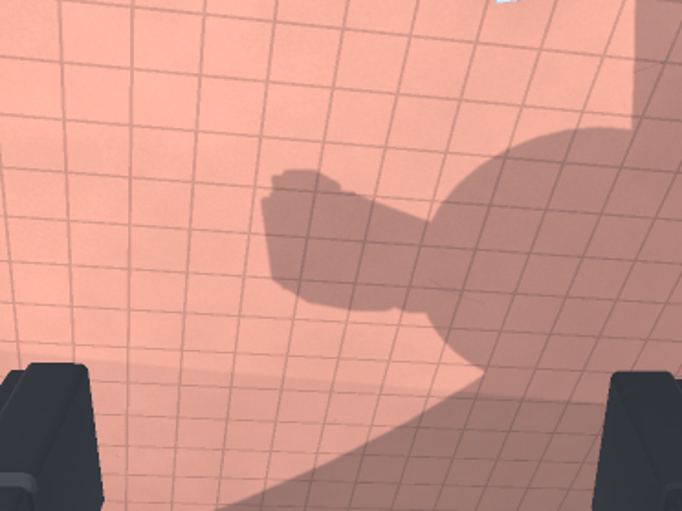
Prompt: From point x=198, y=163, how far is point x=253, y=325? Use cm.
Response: 6.1 centimeters

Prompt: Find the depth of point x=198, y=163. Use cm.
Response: 24.4 centimeters

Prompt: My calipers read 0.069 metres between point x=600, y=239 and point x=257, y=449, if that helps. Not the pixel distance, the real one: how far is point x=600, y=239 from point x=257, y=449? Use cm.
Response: 6.9 centimeters

